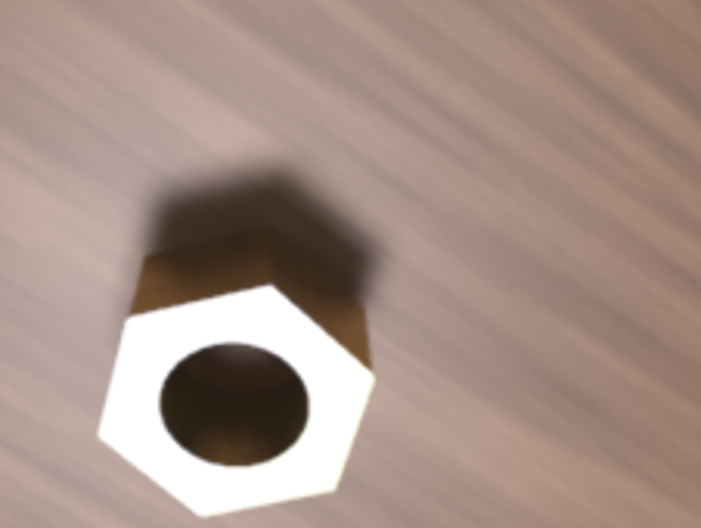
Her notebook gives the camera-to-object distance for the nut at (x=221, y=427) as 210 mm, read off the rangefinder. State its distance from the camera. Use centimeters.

21 centimeters.

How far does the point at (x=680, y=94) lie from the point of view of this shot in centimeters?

19.4 centimeters.

